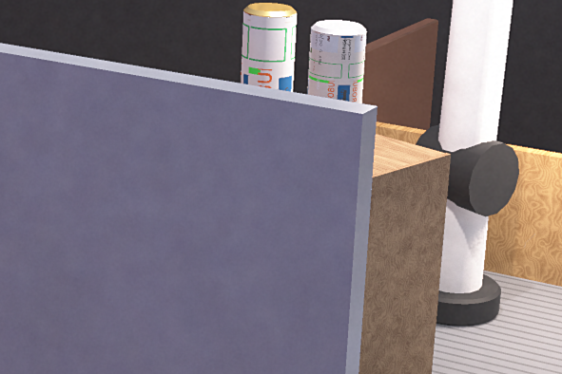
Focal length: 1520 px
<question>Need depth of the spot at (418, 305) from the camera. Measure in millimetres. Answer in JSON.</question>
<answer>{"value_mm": 1559}</answer>
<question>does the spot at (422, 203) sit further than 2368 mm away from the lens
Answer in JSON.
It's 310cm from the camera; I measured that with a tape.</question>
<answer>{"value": true}</answer>
